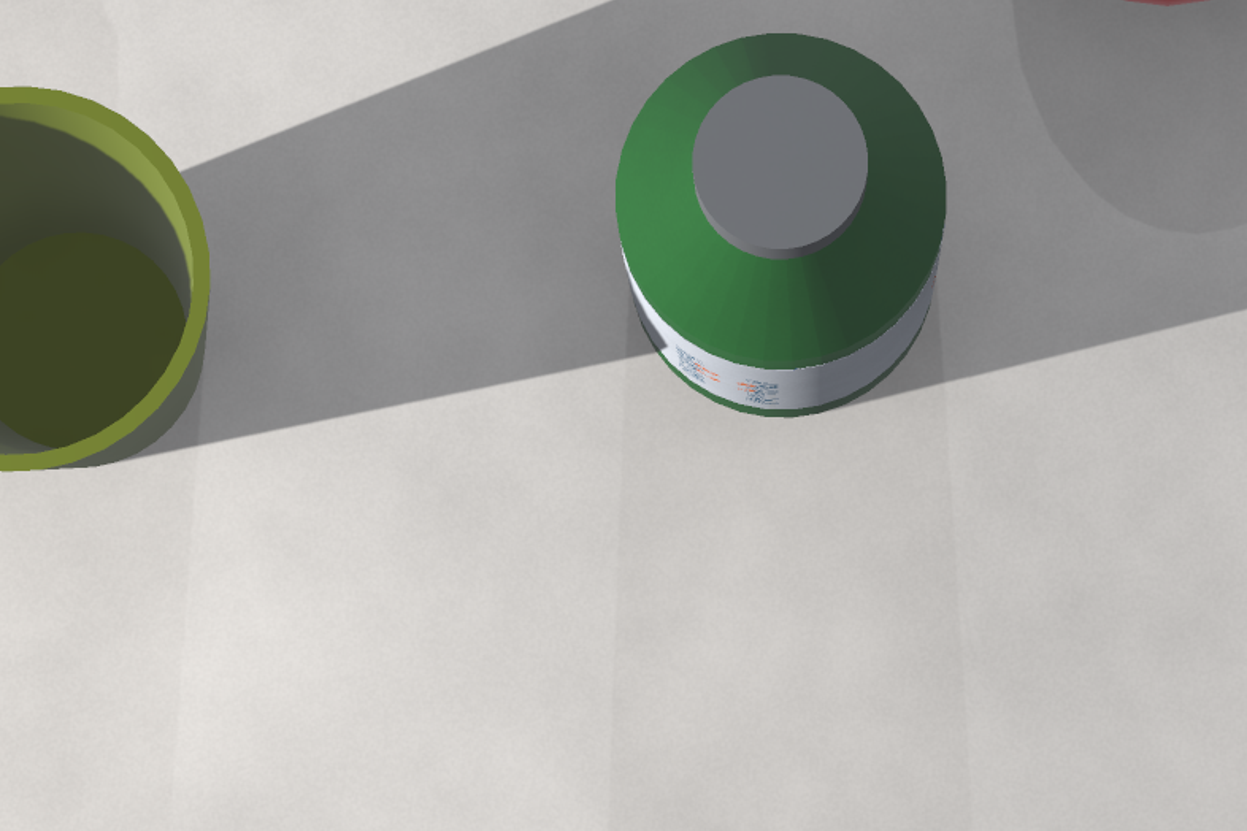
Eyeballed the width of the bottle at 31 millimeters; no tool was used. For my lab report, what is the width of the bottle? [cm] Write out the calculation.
Distance from the camera ≈ 105.8 cm
Endpoints: (619, 225), (943, 225)
Apparent span = 943 - 619 = 324 px
Focal length ≈ 6000 px
Physical span = distance from the camera * apparent span / focal length = 105.8 * 324 / 6000 = 5.7 cm
